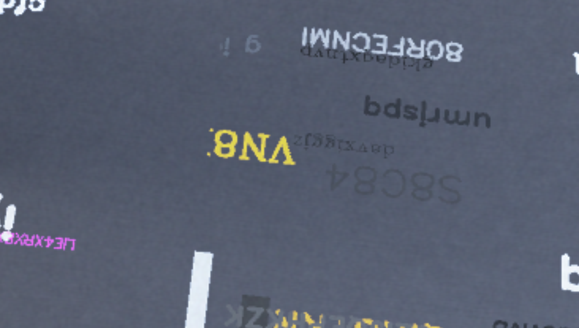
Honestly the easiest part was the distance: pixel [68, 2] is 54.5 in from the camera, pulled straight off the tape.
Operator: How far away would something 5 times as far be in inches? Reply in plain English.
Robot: Going by the figure you gave, it's 272.5 in.
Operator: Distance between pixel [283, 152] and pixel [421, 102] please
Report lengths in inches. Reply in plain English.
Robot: The Euclidean distance from pixel [283, 152] to pixel [421, 102] measures 3.7 in.
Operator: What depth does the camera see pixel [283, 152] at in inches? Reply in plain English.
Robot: Relative to the camera, pixel [283, 152] sits at a depth of 52.6 in.
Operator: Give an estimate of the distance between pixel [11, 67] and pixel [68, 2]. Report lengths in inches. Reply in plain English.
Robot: The direct distance between pixel [11, 67] and pixel [68, 2] works out to 2.4 in.
